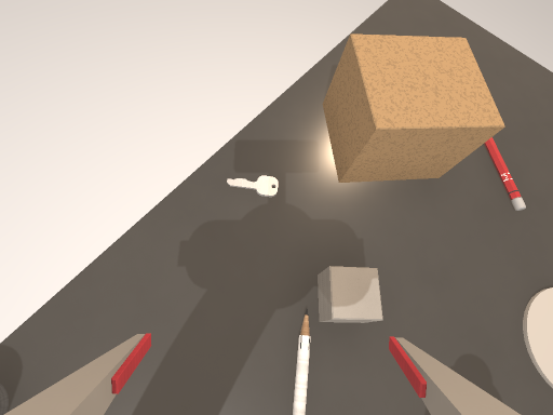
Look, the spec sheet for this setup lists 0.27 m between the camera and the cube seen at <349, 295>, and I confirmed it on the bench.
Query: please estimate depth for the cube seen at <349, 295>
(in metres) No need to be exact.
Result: 0.27 m
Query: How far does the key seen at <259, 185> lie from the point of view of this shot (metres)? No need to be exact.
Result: approximately 0.34 m
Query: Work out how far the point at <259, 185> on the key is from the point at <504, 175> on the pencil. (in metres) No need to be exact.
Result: approximately 0.29 m
